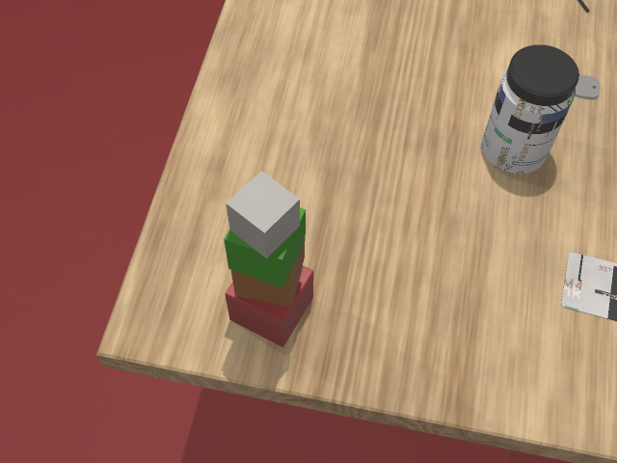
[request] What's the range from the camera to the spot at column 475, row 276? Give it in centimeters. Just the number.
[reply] 66.9
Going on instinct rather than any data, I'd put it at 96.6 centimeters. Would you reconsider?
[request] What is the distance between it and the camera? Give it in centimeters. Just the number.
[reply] 66.9
